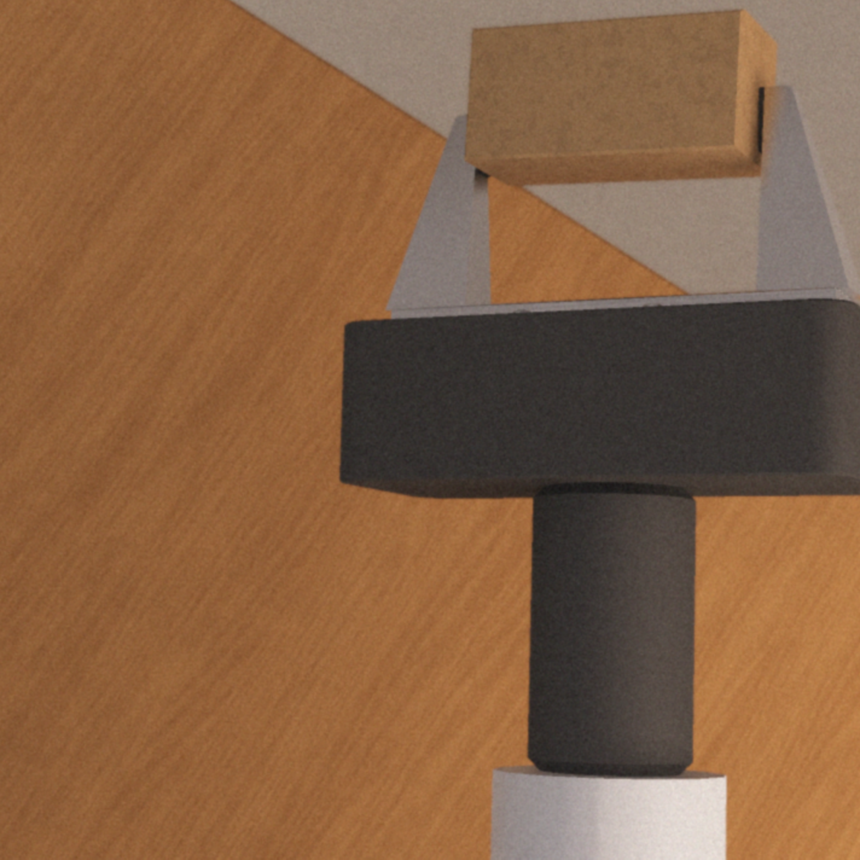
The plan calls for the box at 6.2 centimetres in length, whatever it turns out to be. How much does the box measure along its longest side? 7.4 centimetres.
